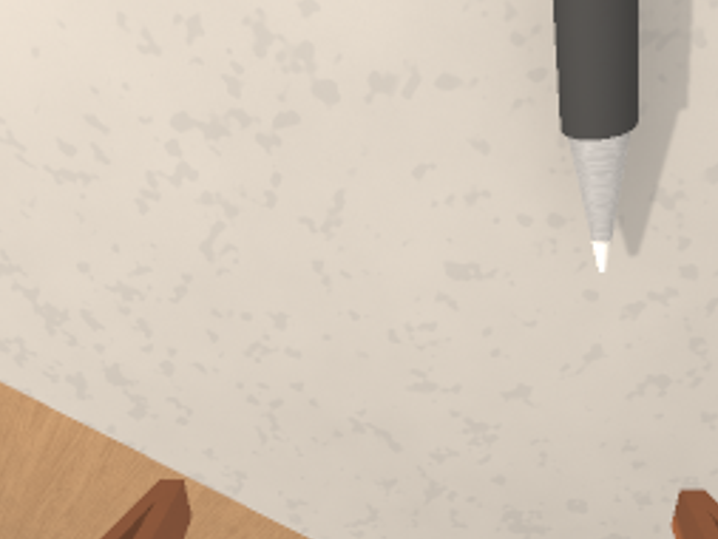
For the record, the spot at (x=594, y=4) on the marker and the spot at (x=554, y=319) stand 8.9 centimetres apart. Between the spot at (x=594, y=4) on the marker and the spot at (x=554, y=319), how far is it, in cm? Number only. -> 8.9
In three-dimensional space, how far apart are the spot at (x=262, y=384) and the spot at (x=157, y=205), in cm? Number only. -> 6.7
